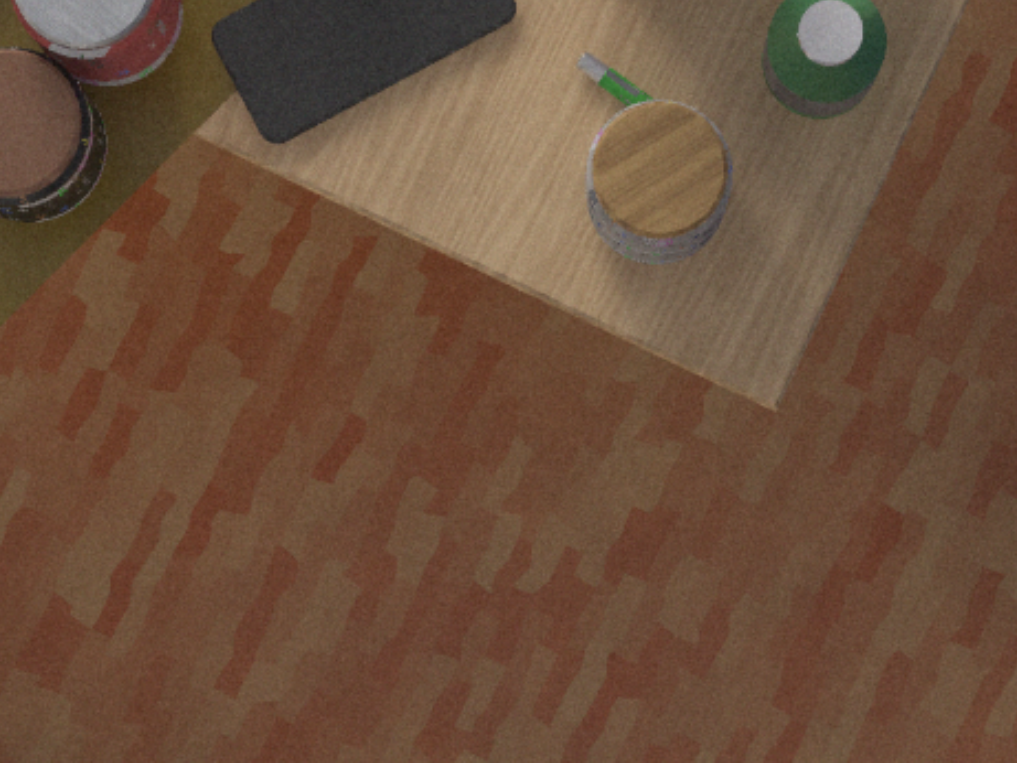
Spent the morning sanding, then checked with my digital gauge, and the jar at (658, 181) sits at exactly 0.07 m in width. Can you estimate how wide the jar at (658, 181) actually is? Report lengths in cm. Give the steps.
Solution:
True size = 7.0 cm (as stated)
Answer: 7.0 cm
